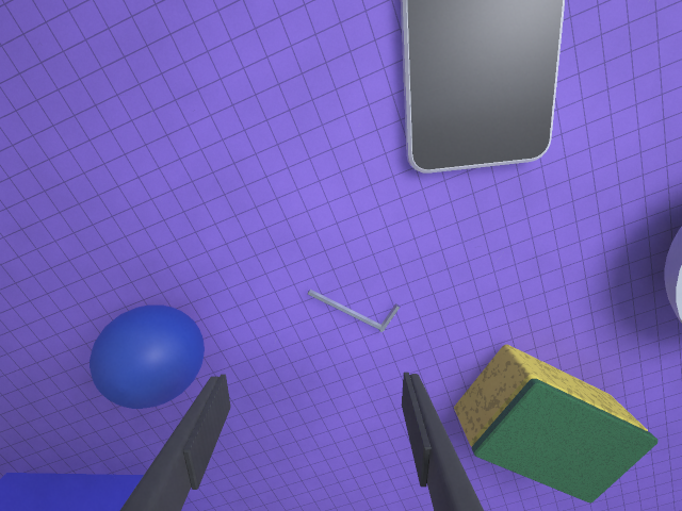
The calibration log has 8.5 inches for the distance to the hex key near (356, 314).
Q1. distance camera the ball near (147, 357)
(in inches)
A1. Around 6.7 inches

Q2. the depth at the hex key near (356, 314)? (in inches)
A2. 8.5 inches

